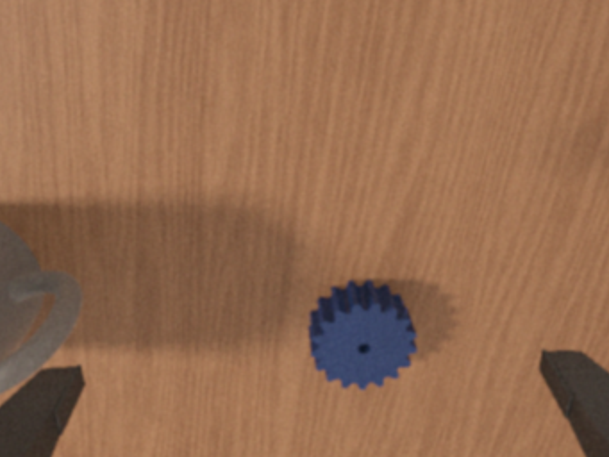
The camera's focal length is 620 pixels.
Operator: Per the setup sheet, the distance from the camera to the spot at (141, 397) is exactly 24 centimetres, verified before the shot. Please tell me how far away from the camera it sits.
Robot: Along the camera's viewing axis, the spot at (141, 397) is 24 centimetres out.
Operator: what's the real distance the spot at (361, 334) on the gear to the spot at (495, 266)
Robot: Measured in 3D, the distance from the spot at (361, 334) on the gear to the spot at (495, 266) is 5.5 centimetres.
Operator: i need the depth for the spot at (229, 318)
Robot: The camera is separated from the spot at (229, 318) by 22.6 centimetres.
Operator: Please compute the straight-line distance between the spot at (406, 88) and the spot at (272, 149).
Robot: The spot at (406, 88) and the spot at (272, 149) are 4.6 centimetres apart.
